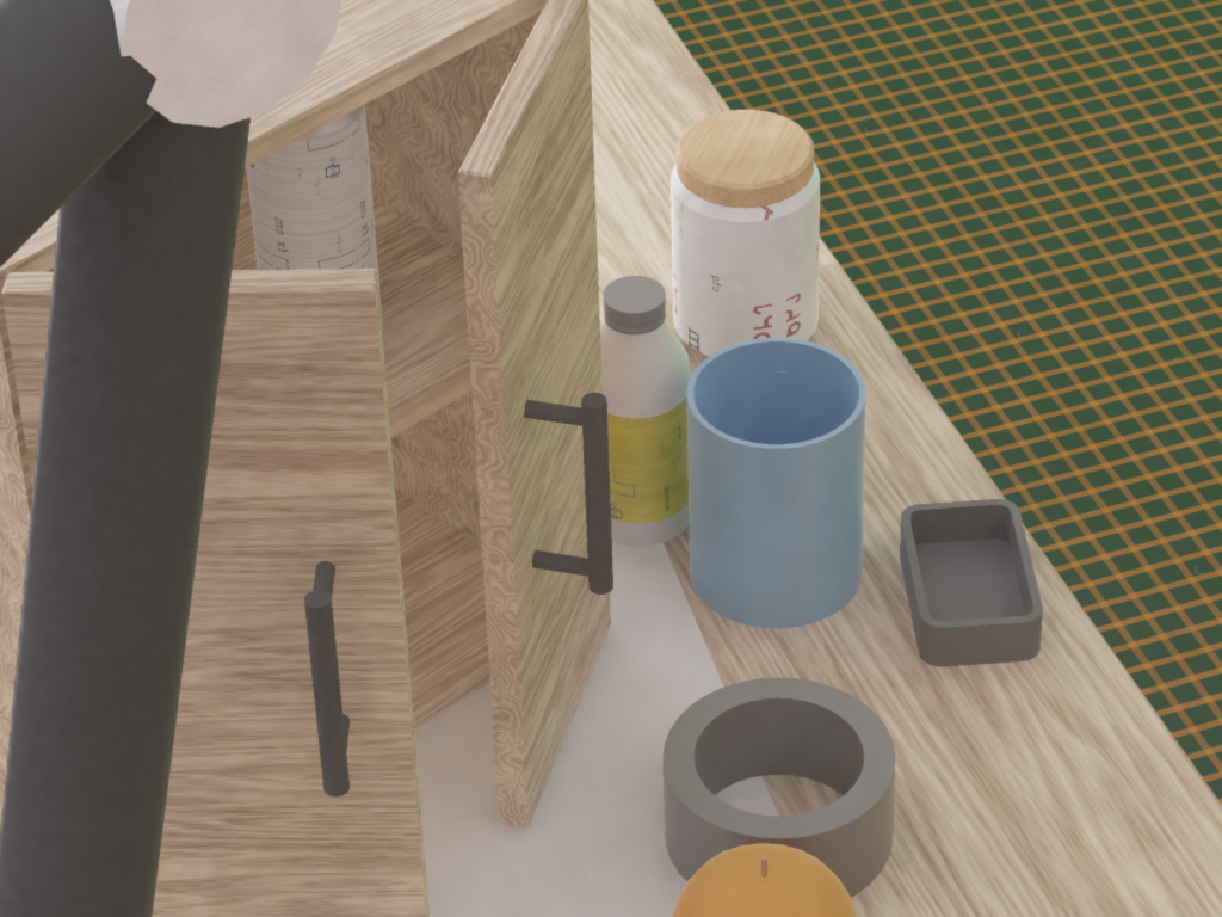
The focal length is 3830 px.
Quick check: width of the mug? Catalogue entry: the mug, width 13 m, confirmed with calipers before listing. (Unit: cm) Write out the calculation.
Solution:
13 m can't be right, so I'll go by the picture.
Depth ~ 182.2 cm
Opposite edges: (689, 482), (863, 482)
Size in pixels = 863 - 689 = 174 px
Actual size = depth * size in pixels / focal length = 182.2 * 174 / 3830 = 8.3 cm
